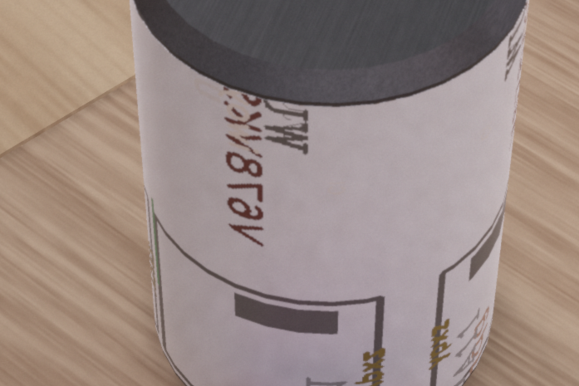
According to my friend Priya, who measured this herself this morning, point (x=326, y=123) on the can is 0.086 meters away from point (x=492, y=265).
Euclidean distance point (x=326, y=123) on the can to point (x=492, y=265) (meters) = 0.086
